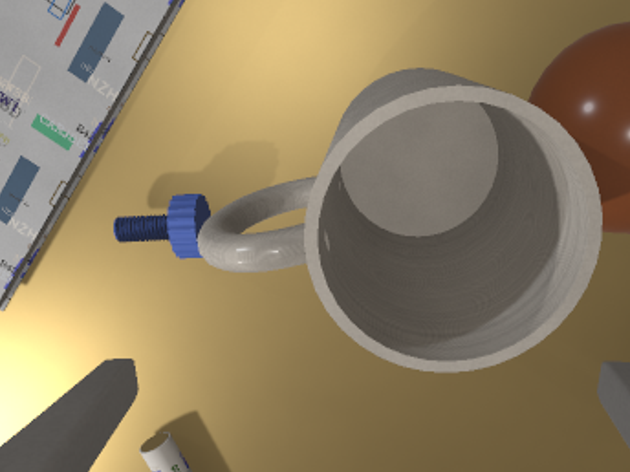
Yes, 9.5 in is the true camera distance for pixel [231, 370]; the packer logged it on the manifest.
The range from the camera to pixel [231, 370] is 9.5 in.
